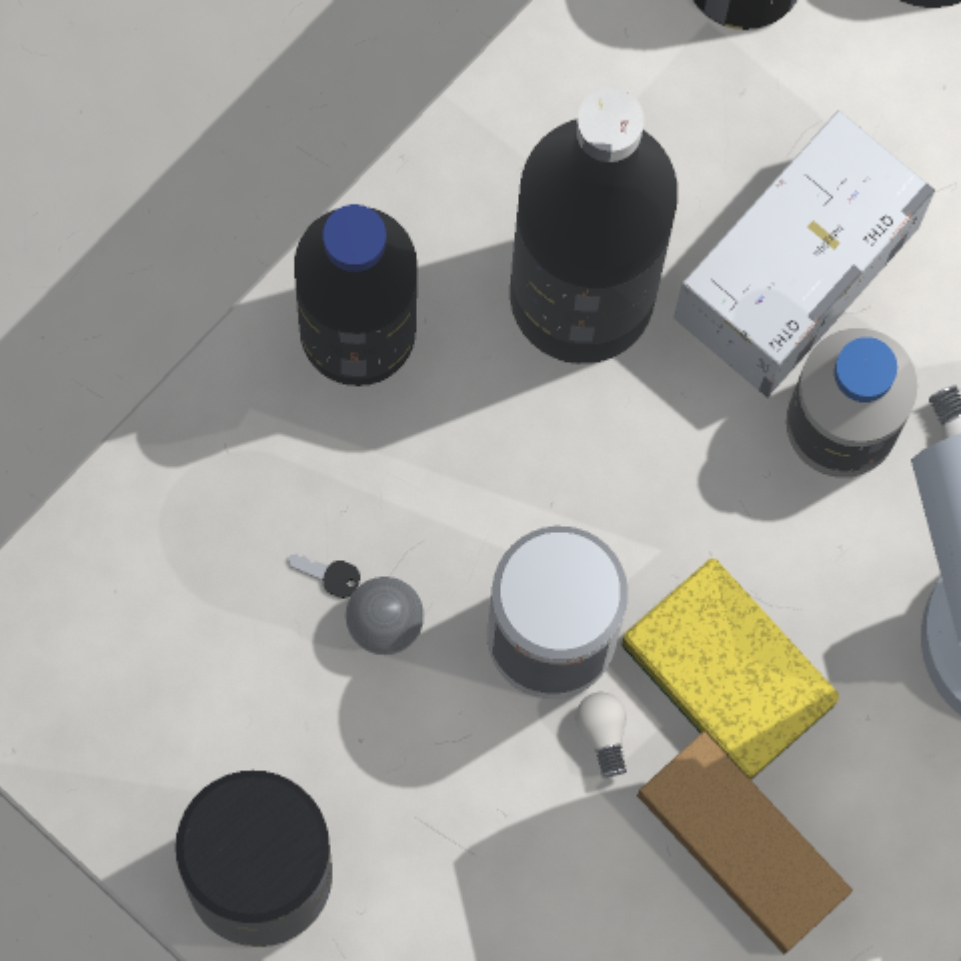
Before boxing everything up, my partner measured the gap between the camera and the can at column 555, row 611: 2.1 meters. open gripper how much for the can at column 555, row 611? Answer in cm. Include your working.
Distance: about 210.0 cm (given)
Endpoints: (491, 596), (619, 628)
Span in the image = sqrt((619 - 491)^2 + (628 - 596)^2) = 132 px
Focal length: about 4250 px
Physical span = distance * span in the image / focal length = 210.0 * 132 / 4250 = 6.5 cm
